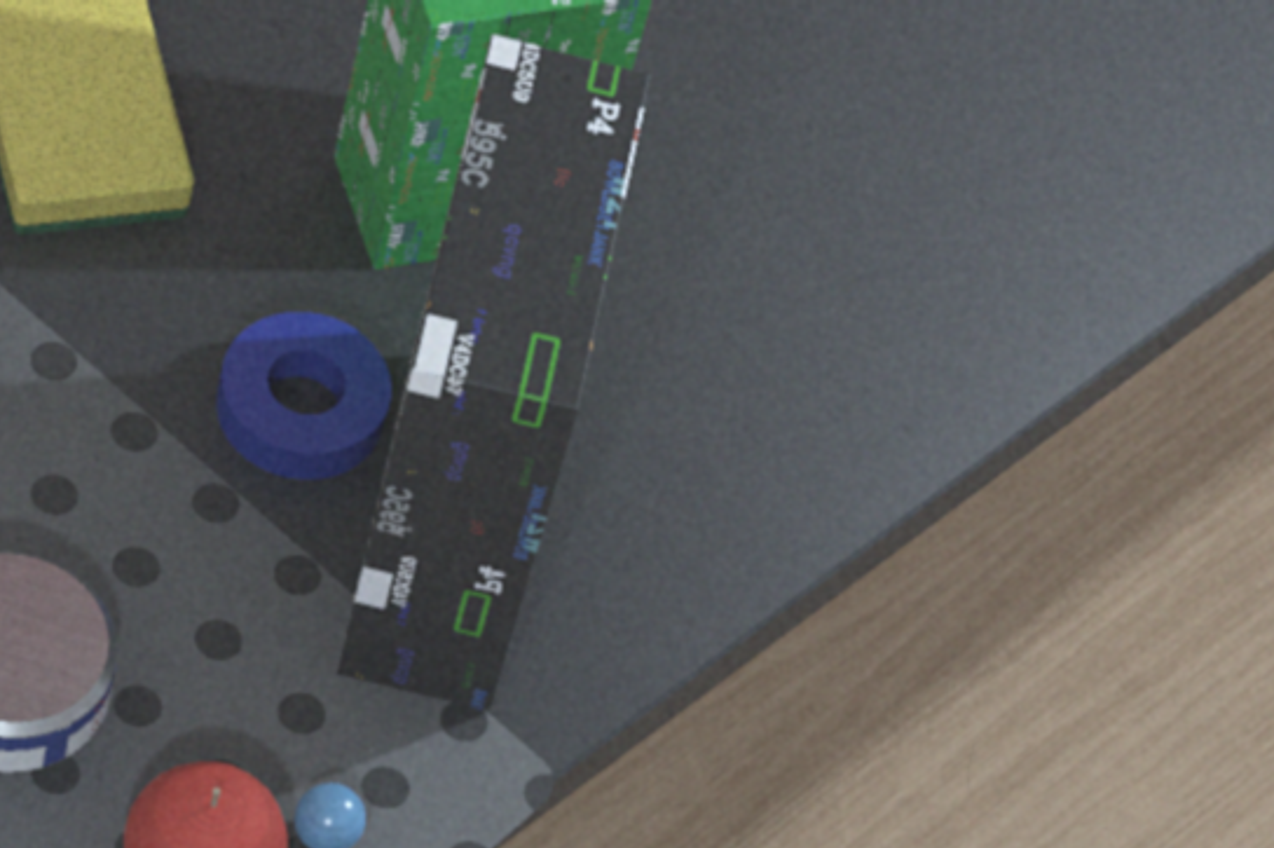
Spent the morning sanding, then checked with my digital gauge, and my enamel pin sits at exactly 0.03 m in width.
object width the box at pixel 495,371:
0.06 m
